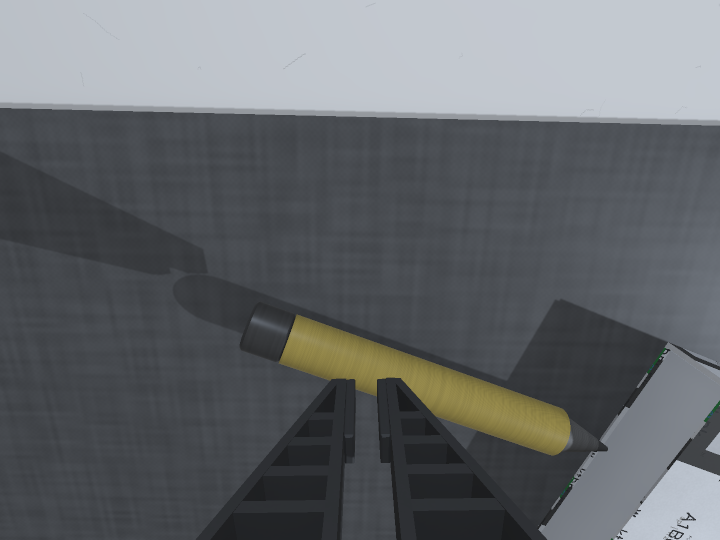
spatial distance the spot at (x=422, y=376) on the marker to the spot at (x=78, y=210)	0.133 m
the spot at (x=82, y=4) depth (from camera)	0.132 m
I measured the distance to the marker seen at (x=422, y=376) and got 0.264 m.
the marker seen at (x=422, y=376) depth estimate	0.264 m
